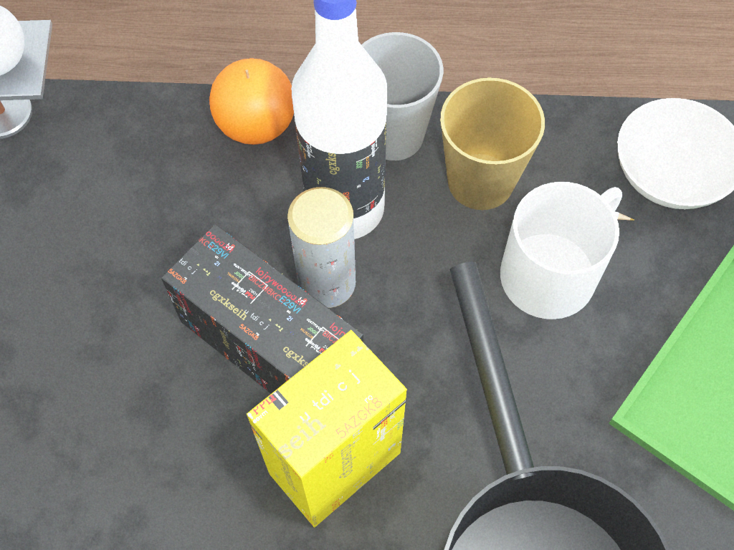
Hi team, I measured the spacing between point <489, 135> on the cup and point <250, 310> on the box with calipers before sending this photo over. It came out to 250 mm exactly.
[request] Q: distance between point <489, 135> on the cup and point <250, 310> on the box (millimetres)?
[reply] 250 mm.
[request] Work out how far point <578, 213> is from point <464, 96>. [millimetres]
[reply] 121 mm.
